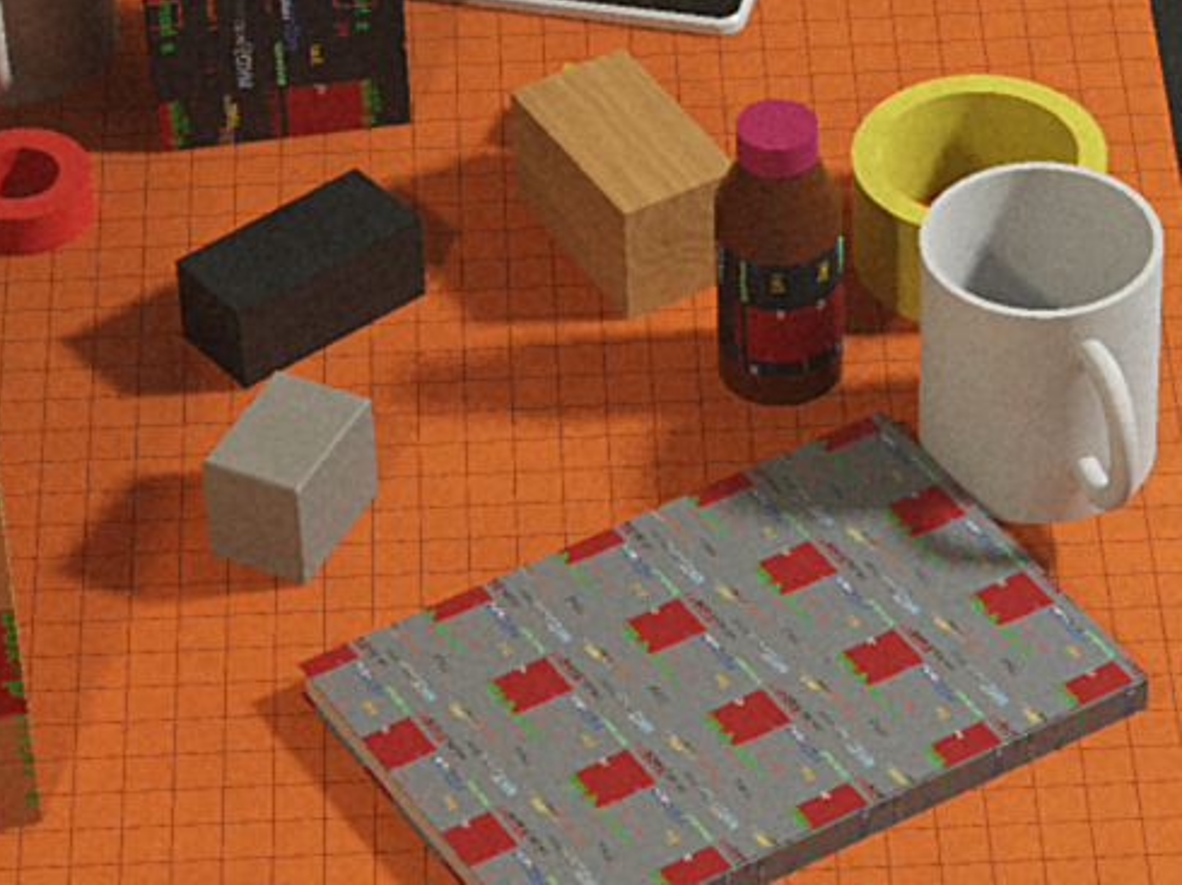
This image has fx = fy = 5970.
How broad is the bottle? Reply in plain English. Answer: In reality, the bottle is 5 cm wide.
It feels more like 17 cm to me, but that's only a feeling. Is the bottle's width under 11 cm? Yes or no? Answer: yes
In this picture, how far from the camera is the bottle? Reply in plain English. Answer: The bottle sits 218 cm from the camera.
